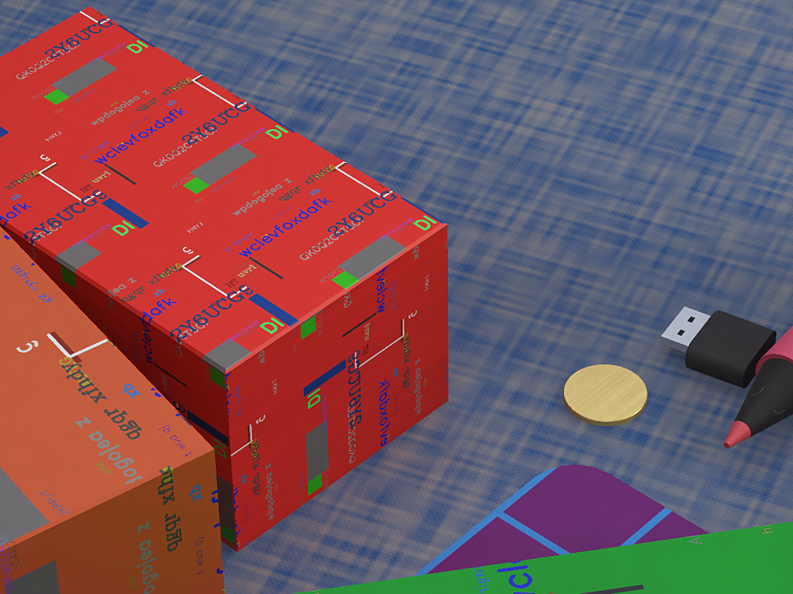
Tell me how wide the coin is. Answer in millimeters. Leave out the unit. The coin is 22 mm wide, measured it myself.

22

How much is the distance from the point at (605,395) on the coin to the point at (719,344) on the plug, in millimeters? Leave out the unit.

34

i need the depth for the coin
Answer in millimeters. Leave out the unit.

862

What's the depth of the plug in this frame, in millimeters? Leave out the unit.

868

